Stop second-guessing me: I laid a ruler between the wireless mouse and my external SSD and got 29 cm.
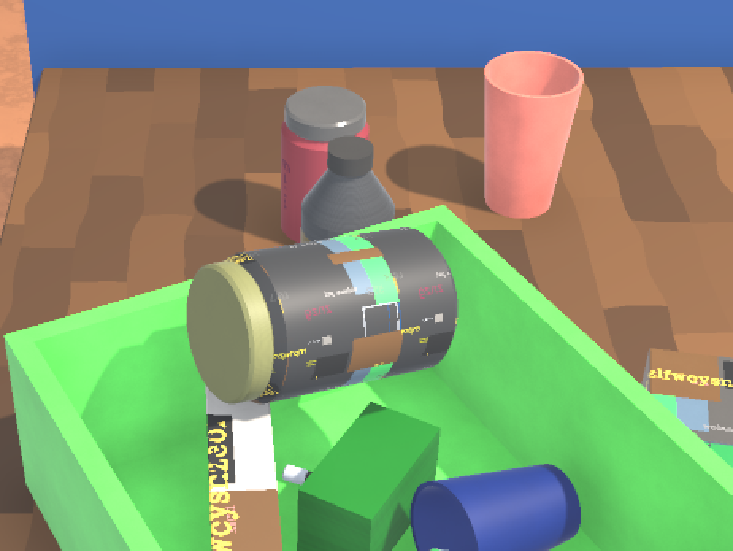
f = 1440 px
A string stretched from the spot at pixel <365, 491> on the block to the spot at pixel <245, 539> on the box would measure 11.2 cm.
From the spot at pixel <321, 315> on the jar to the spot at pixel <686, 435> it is 20.4 cm.
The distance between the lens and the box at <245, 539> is 72.6 cm.
